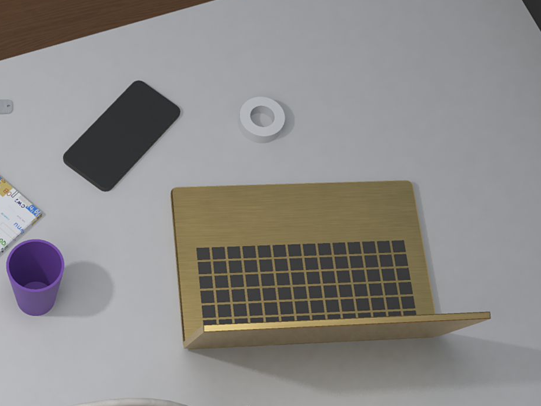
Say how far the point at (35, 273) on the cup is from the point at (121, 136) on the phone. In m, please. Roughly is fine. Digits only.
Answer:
0.2
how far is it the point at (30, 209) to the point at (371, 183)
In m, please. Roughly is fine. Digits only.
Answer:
0.4
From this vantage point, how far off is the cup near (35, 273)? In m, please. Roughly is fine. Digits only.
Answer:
1.6
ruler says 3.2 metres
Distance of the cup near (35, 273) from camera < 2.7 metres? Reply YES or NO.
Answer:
NO
